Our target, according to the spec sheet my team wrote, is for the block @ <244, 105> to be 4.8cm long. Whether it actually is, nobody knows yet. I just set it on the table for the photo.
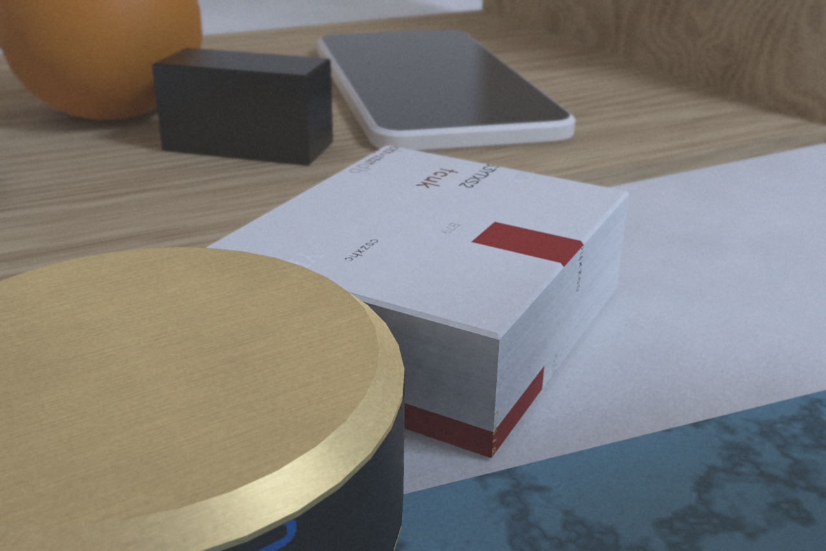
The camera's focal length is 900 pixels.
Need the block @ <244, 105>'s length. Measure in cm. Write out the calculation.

Distance from the camera ≈ 30.3 cm
Opposite edges: (156, 99), (332, 113)
Apparent size = √((332 - 156)² + (113 - 99)²) = 177 px
True size = distance from the camera × apparent size / focal length = 30.3 × 177 / 900 = 6.0 cm
